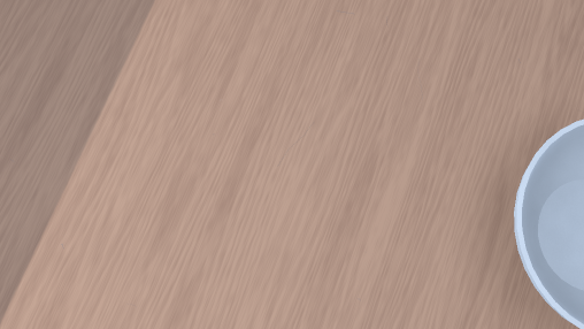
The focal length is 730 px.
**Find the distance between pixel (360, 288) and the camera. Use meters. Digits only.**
0.414

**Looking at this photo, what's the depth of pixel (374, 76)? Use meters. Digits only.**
0.443

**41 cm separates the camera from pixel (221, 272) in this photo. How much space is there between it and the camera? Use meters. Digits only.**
0.41

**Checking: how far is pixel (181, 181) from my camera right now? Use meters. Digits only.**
0.418

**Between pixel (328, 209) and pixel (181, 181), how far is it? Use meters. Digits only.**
0.087

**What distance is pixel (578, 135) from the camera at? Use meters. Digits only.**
0.42

